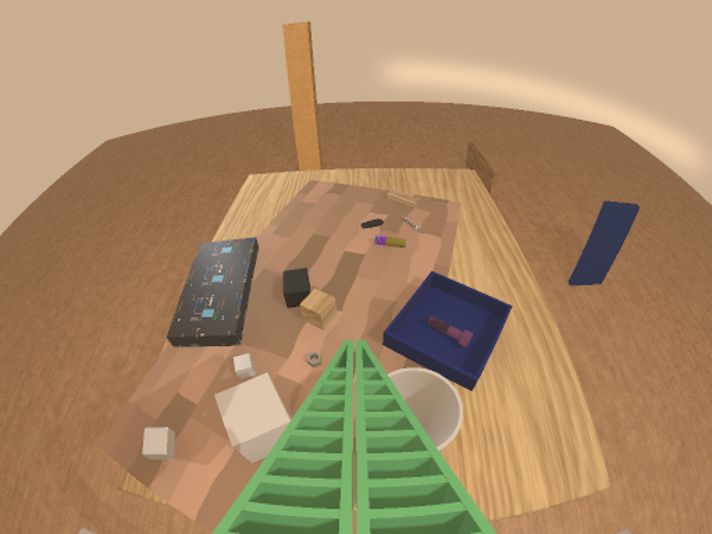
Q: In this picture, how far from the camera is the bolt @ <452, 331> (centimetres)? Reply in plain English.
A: Roughly 38.6 centimetres from the viewpoint.
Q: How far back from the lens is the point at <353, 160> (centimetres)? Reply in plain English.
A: 279.7 centimetres, roughly.
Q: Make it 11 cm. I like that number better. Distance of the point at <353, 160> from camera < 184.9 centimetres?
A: no
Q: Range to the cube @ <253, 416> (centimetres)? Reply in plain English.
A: About 27.3 centimetres.
